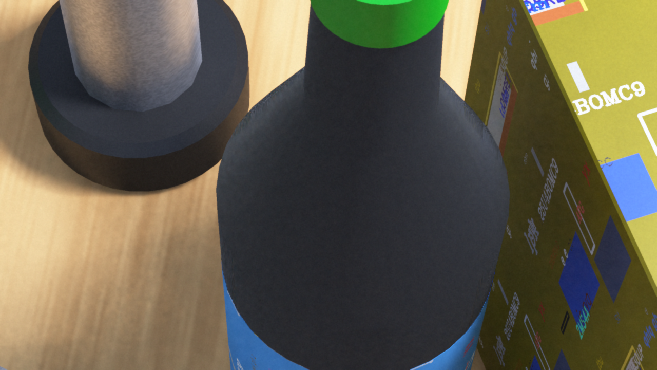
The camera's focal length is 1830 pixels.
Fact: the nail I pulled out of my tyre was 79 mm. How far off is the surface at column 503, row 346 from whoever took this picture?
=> Roughly 612 mm.
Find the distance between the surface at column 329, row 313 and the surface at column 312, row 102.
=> Roughly 65 mm.
